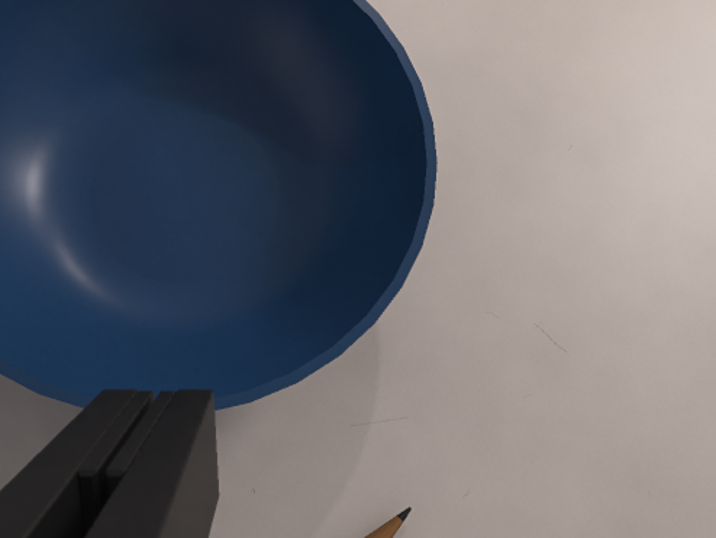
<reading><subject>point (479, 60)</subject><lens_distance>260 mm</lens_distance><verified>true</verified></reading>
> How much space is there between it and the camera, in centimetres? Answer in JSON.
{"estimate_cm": 26}
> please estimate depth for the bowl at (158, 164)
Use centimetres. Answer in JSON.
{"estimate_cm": 22.6}
